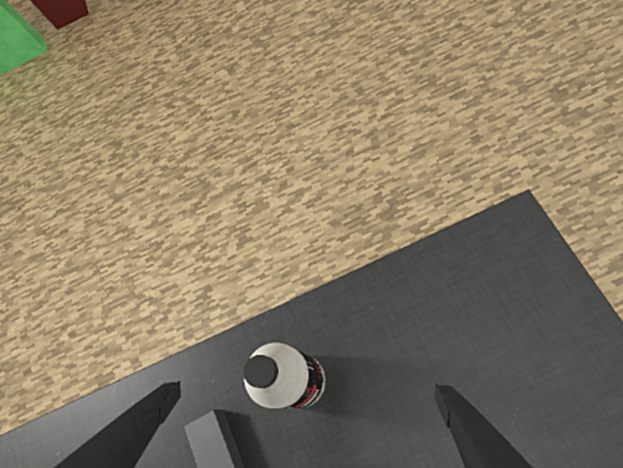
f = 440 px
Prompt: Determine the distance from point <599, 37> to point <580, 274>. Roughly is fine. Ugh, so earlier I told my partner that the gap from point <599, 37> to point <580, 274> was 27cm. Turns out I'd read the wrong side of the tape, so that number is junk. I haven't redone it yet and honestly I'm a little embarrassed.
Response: about 131cm

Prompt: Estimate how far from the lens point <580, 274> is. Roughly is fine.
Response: about 52cm

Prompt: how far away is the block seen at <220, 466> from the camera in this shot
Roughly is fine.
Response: about 50cm

